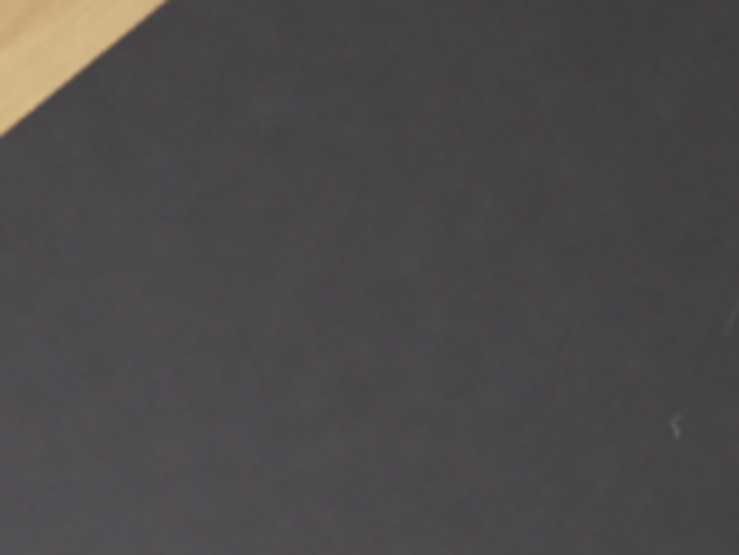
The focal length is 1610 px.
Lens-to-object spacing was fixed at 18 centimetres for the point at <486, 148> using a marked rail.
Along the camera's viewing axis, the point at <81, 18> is 16.9 centimetres out.
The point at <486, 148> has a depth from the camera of 18 centimetres.
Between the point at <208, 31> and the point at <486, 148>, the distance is 3.3 centimetres.
